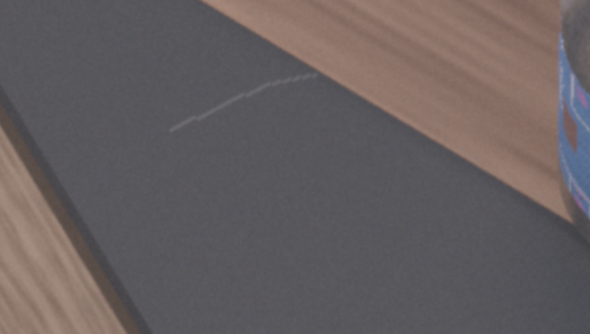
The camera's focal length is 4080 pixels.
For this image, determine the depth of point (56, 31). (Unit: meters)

Around 0.925 m.

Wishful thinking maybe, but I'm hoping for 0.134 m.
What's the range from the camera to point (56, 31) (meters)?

Around 0.925 m.

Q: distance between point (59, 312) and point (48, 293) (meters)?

Roughly 0.01 m.

